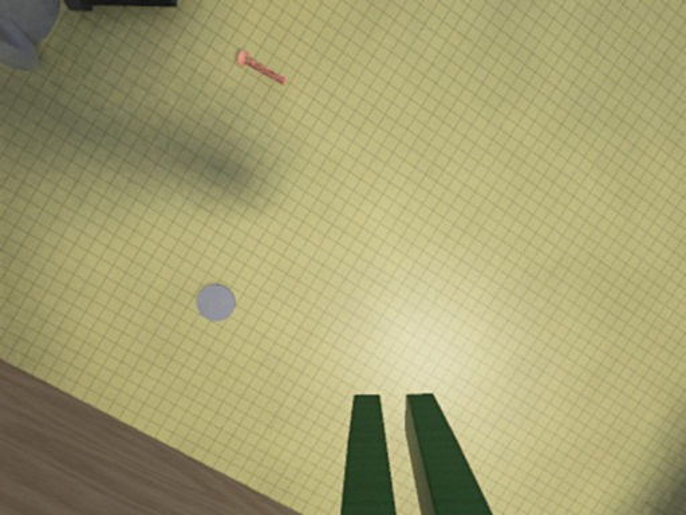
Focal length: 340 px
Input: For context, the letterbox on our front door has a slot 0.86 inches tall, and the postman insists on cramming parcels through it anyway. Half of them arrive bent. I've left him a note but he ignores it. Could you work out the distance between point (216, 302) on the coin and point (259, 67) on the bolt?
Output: 6.1 inches
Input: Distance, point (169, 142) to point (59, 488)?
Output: 14.2 inches
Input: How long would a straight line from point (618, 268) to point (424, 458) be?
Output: 10.5 inches
